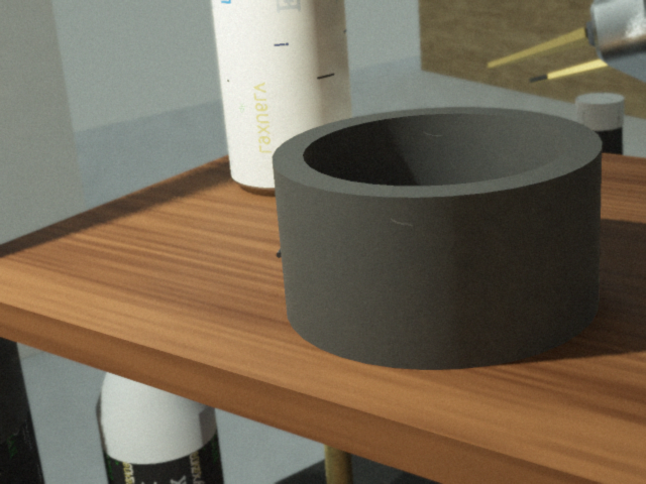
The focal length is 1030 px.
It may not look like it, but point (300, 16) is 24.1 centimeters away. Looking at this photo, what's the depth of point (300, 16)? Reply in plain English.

Using the given value, 24.1 centimeters.

